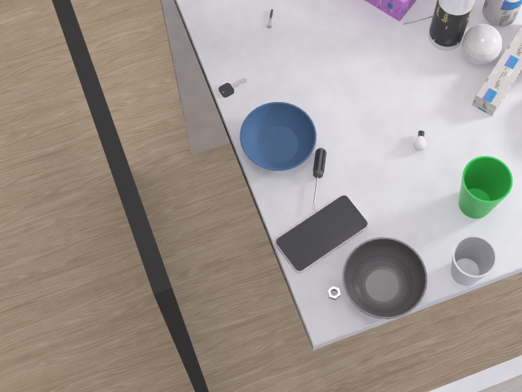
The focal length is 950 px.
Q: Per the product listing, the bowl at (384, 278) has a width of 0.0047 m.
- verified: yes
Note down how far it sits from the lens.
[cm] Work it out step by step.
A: 0.0047 m can't be right, so I'll go by the picture.
Actual size: about 14.0 cm
Edges: (342, 278), (426, 278)
Size in the image = 426 - 342 = 84 px
Distance = focal length * actual size / size in the image = 950 * 14.0 / 84 = 158.3 cm
